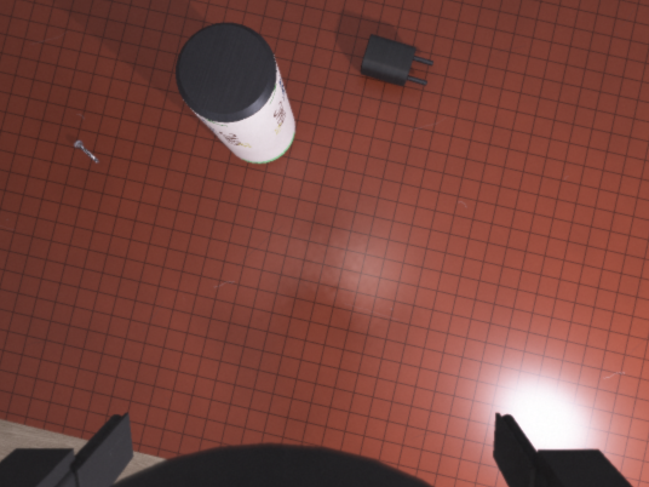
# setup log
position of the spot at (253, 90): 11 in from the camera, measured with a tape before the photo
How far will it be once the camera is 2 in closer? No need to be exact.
9 in

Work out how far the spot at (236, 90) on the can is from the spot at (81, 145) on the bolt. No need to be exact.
8 in

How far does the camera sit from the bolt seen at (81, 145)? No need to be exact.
16 in

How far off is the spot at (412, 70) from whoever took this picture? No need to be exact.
16 in

